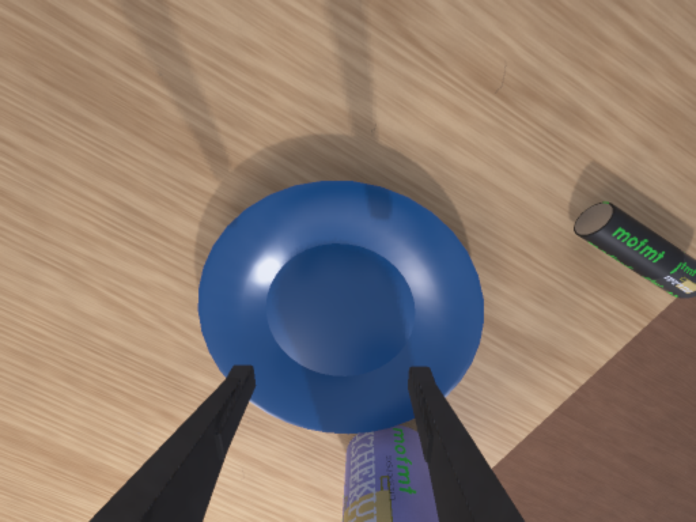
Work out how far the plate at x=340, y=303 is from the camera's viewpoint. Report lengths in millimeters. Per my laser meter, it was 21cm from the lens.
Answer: 210
